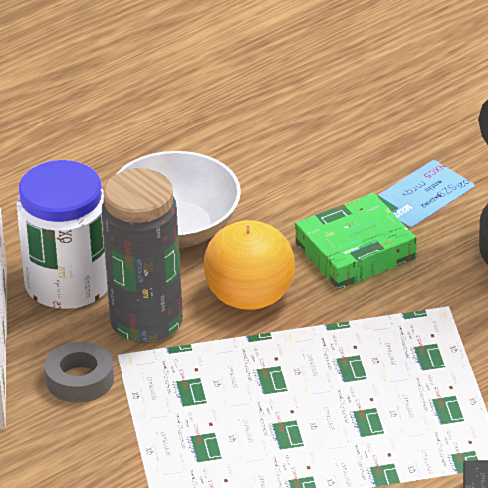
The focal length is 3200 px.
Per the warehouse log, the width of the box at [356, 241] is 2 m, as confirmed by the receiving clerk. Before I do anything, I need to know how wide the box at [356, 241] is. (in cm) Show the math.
2 m can't be right, so I'll go by the picture.
Depth ≈ 289.0 cm
Edge pixels: (310, 258), (402, 222)
Apparent size = √((402 - 310)² + (258 - 222)²) = 99 px
Actual size = depth · apparent size / focal length = 289.0 · 99 / 3200 = 8.9 cm
